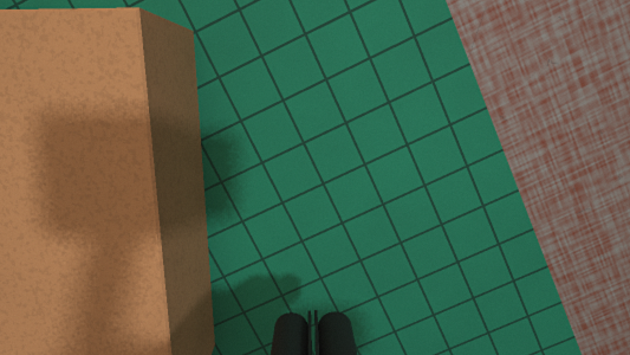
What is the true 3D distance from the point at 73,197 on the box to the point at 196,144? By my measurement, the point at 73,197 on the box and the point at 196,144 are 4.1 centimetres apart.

4.1 centimetres

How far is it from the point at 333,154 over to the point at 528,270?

7.4 centimetres

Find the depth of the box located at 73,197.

9.2 centimetres

